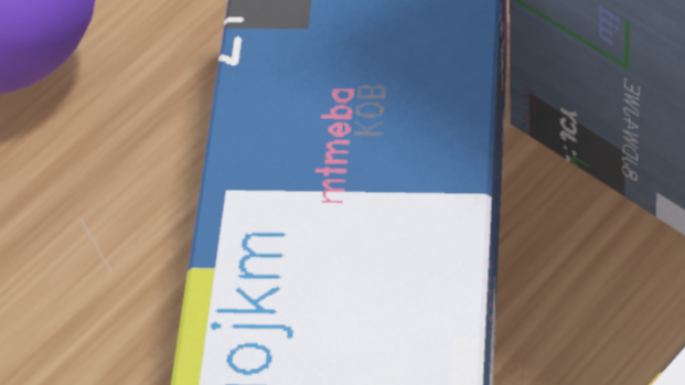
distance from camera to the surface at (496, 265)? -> 52.9 cm
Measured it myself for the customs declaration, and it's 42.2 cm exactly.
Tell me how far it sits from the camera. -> 42.2 cm
